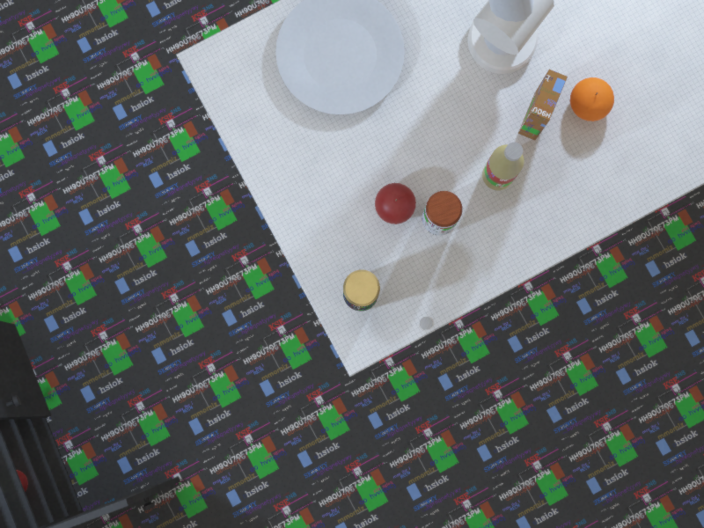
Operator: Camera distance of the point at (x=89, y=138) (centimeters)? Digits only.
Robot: 328
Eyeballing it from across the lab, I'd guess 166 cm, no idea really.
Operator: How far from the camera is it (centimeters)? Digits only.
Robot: 328
